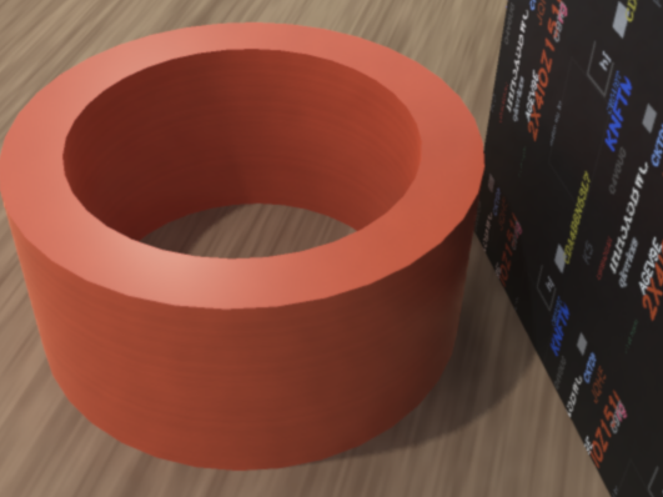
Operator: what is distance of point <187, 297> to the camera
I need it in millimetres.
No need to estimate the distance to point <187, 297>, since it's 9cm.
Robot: 90 millimeters
